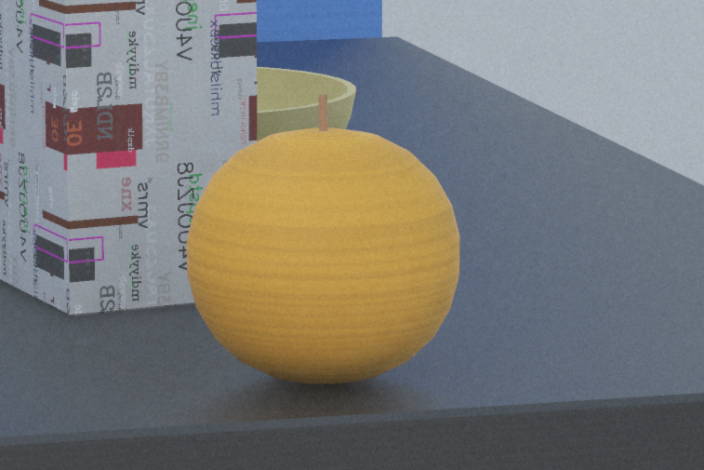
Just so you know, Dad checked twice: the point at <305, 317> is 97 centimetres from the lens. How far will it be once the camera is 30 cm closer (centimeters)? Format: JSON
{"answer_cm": 67}

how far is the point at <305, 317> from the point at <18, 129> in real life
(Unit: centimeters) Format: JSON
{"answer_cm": 16.9}

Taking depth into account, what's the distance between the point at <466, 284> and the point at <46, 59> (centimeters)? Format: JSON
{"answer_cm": 13.9}

